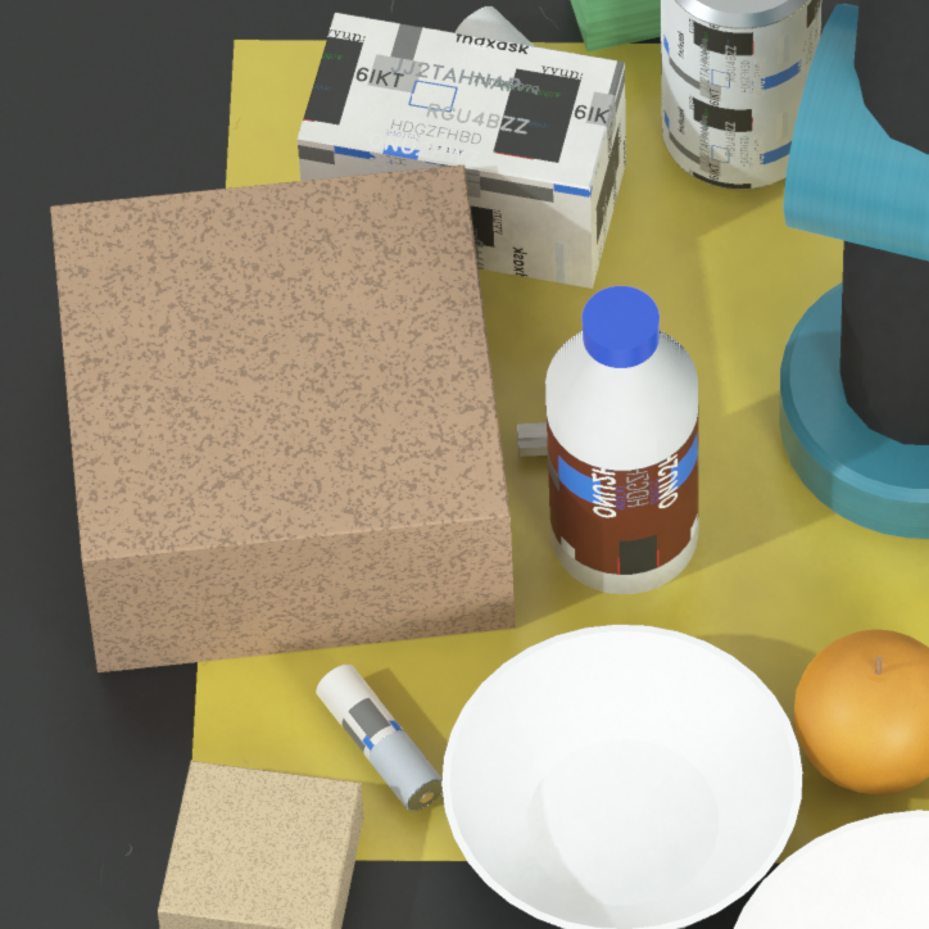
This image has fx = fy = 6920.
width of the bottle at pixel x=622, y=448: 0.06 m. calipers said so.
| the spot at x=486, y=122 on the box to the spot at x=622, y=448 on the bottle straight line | 0.2 m |
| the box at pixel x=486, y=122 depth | 2.87 m |
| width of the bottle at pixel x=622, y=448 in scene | 0.06 m |
